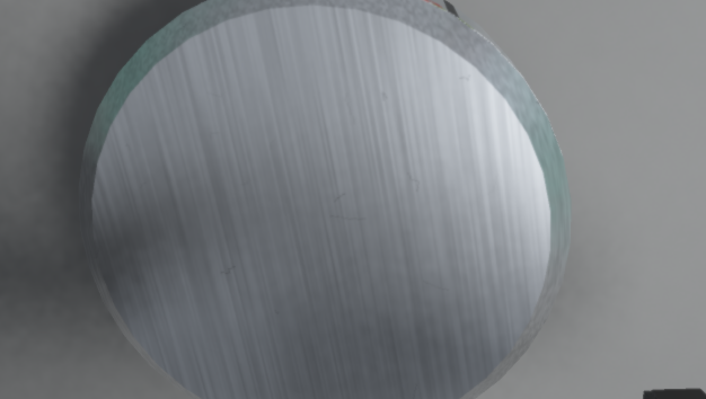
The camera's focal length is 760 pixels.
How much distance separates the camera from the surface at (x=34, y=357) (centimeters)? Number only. 18.1
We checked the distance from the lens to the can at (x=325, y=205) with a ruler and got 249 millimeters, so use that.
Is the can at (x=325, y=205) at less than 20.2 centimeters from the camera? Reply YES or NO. NO
